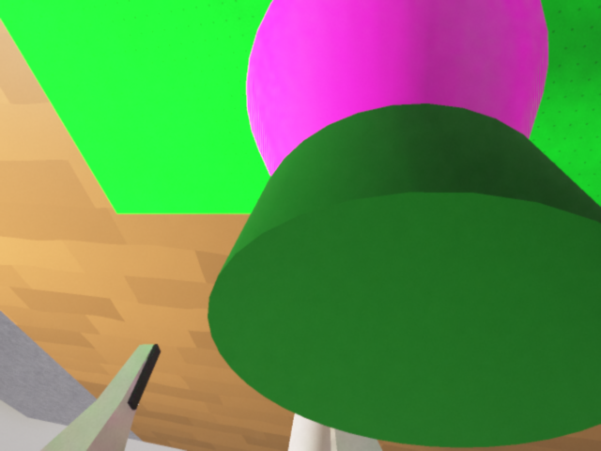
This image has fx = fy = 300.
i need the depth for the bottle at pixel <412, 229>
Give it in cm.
1.5 cm.

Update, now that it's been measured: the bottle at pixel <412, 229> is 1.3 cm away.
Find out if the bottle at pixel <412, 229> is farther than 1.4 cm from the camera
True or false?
False.

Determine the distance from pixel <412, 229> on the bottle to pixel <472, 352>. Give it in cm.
1 cm.

